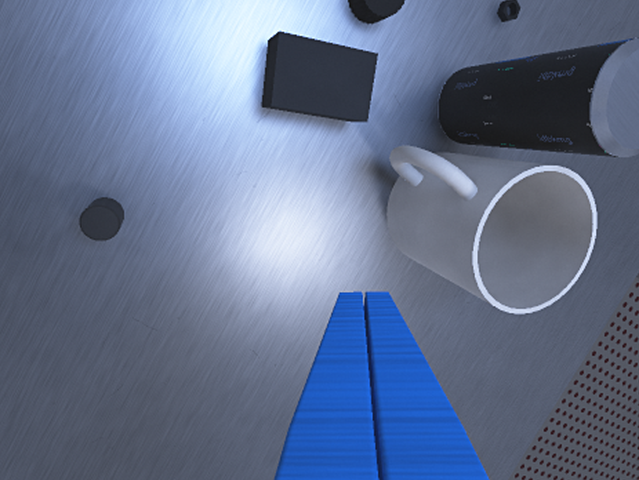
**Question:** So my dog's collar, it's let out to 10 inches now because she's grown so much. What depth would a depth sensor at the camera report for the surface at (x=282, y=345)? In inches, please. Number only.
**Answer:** 12.8

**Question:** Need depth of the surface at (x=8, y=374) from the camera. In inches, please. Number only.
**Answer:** 10.7

